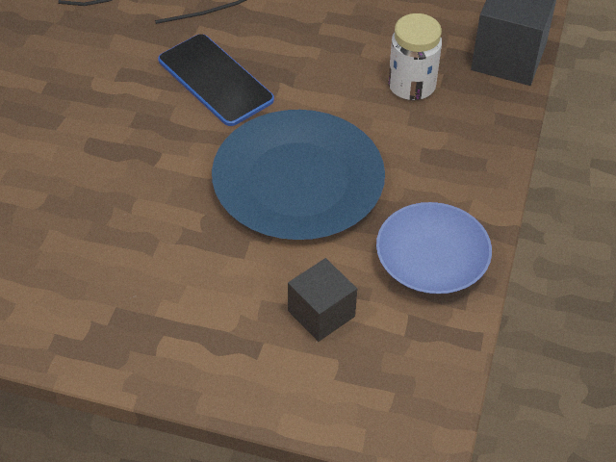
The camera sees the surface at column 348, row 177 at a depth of 139.2 cm.
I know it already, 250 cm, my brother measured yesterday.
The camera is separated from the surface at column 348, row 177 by 250 cm.
